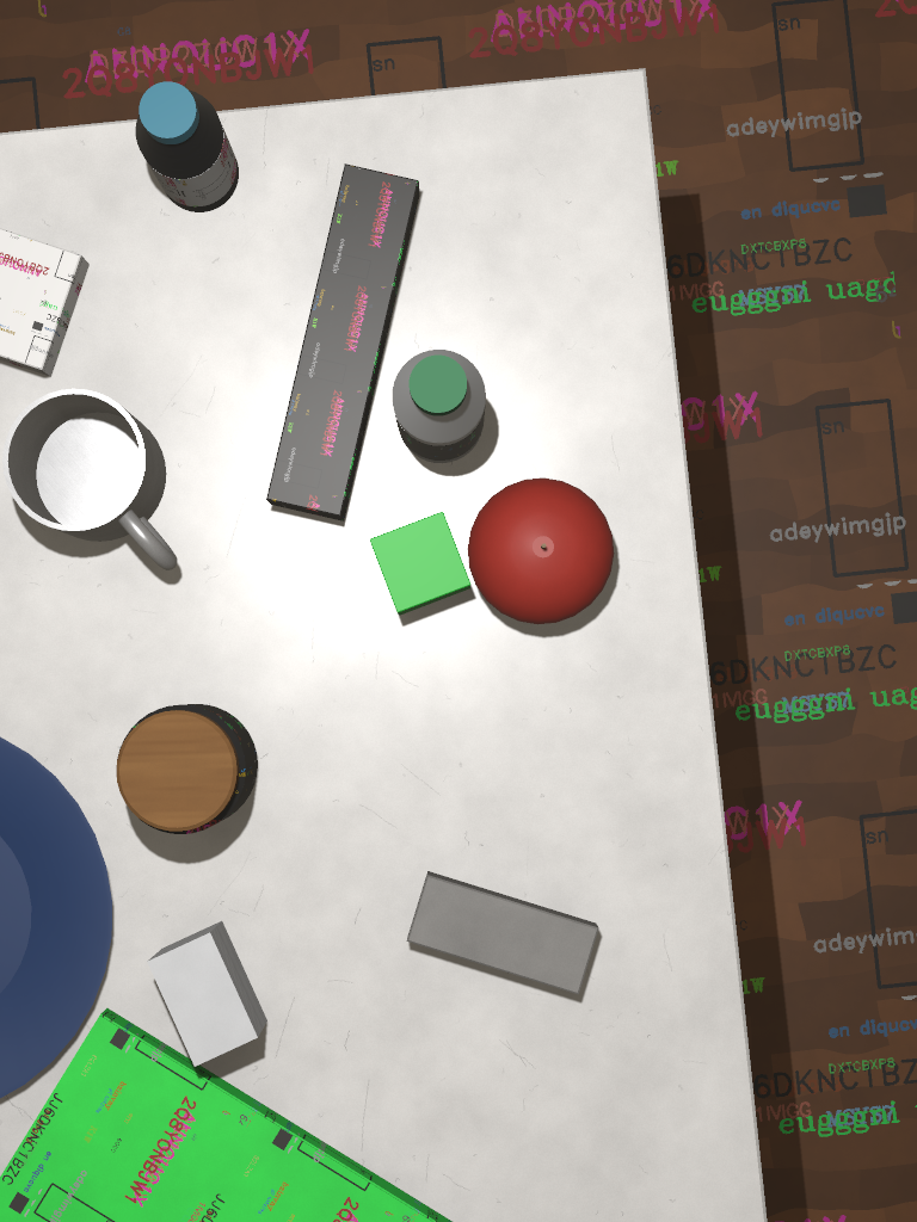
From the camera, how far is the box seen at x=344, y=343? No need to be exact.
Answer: 121 cm
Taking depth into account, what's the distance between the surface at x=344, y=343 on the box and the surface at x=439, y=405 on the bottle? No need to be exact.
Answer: 14 cm
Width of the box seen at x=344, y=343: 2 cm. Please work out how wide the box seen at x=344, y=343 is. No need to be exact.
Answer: 2 cm
